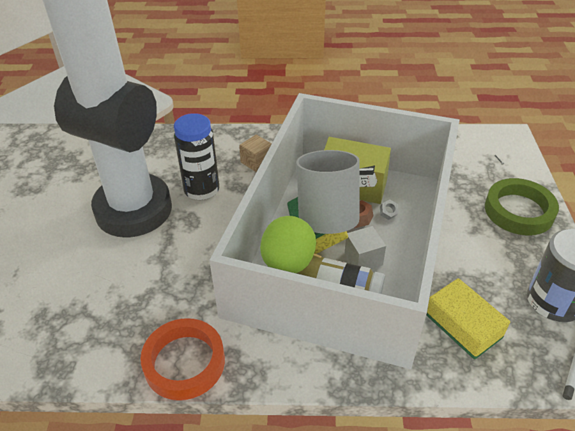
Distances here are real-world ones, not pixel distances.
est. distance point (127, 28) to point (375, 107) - 92.5 in
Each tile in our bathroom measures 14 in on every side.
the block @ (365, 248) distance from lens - 31.8 in
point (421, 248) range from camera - 33.9 in
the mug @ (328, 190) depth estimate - 28.8 in
